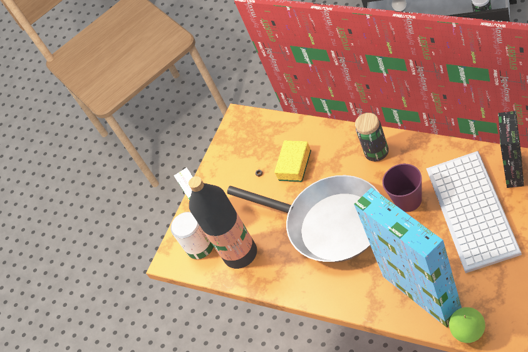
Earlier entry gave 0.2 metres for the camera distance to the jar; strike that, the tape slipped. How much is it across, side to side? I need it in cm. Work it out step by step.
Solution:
Depth ~ 226.0 cm
Endpoints: (359, 141), (383, 133)
Apparent span = sqrt((383 - 359)**2 + (141 - 133)**2) = 25 px
Focal length ~ 940 px
Actual span = depth * apparent span / focal length = 226.0 * 25 / 940 = 6.0 cm
